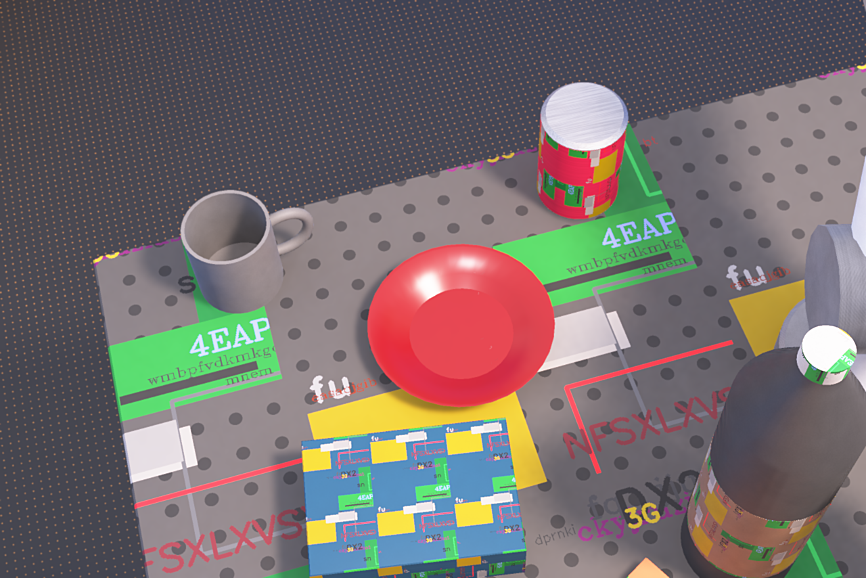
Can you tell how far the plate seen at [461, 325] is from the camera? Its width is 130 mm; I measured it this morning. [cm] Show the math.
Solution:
Actual span = 13.0 cm, as given
Edges: (367, 325), (554, 325)
Span in the image = 554 - 367 = 187 px
Focal length ≈ 1260 px
Distance from the camera = focal length * actual span / span in the image = 1260 * 13.0 / 187 = 87.6 cm
